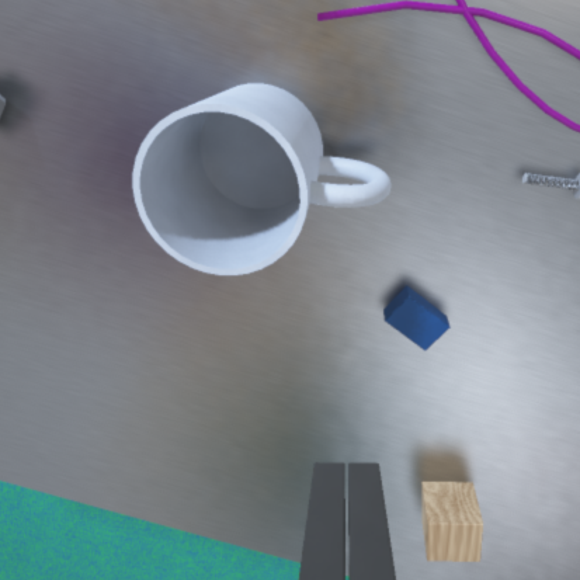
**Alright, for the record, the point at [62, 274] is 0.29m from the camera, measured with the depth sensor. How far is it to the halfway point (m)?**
0.145

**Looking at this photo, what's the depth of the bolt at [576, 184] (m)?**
0.226

